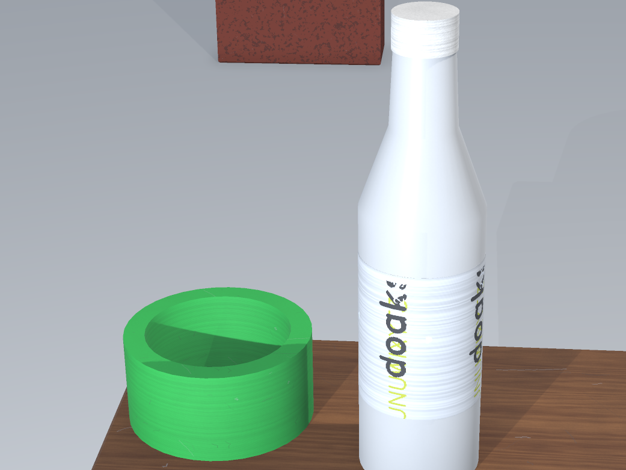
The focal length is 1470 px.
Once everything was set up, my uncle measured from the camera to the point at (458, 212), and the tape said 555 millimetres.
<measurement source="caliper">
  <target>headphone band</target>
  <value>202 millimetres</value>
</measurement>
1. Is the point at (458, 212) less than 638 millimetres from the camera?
Yes.
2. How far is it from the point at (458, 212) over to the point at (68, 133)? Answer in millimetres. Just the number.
2115
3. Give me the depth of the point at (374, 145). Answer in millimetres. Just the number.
2529
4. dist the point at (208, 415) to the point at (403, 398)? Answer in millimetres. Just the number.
86
